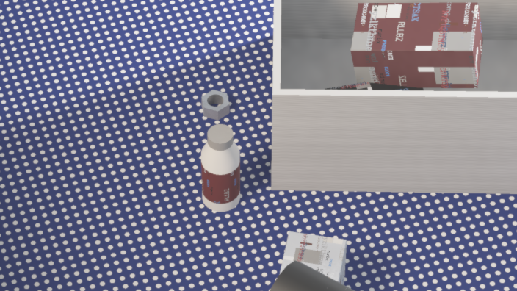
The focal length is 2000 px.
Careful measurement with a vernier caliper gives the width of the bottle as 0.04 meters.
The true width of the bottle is 0.04 meters.
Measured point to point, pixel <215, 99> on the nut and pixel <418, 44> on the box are 0.25 meters apart.
